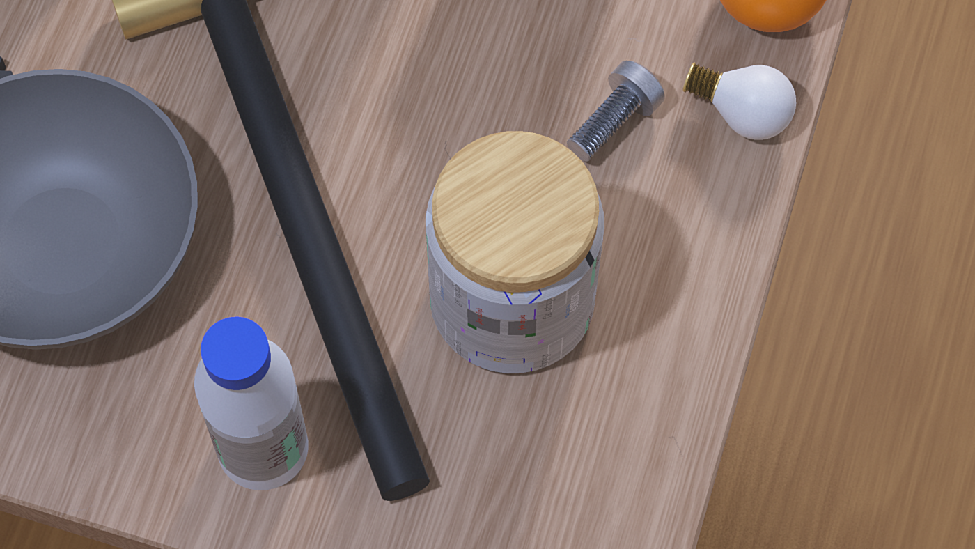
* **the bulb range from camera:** 45 inches.
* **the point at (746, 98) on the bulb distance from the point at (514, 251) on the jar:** 7.5 inches.
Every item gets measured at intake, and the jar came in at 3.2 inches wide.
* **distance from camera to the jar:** 40.1 inches.
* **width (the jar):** 3.2 inches.
